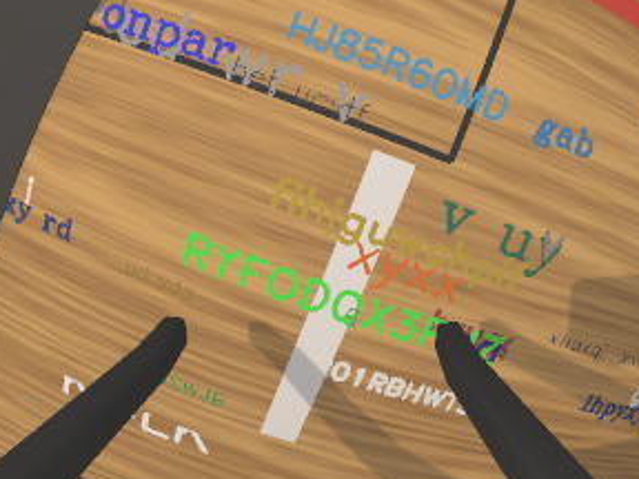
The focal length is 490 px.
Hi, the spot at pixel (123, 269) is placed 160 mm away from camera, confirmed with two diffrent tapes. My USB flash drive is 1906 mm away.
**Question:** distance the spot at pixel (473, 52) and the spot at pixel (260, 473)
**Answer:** 175 mm.

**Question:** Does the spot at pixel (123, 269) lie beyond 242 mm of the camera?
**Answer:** No.

